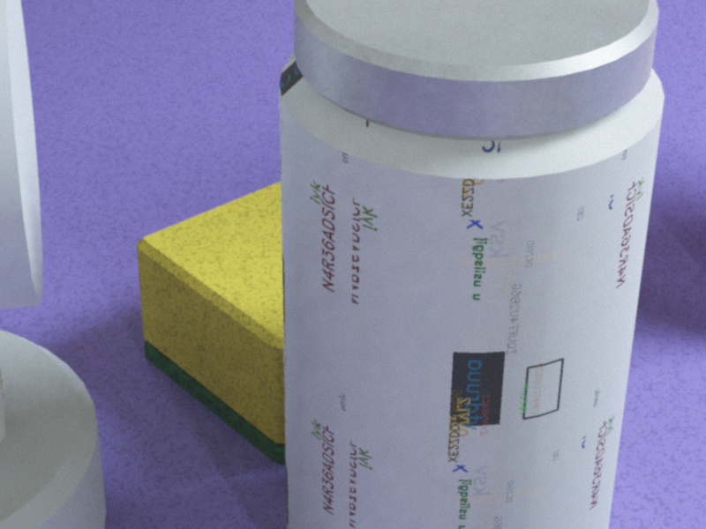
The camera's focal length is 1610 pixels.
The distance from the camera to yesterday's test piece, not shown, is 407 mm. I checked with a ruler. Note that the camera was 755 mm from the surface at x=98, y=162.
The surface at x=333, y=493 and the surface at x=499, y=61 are 150 mm apart.
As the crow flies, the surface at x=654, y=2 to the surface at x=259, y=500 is 231 mm.
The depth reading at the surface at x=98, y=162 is 755 mm.
